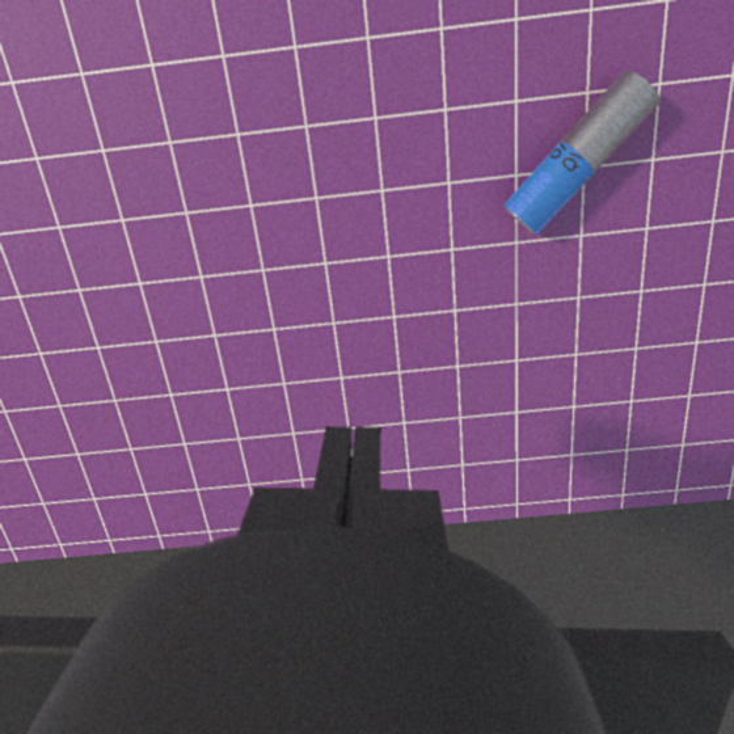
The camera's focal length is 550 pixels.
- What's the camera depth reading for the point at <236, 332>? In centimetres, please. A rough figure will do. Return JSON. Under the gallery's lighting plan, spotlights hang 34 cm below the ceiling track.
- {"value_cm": 20}
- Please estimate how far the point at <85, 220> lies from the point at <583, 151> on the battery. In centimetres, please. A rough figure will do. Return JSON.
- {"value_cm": 16}
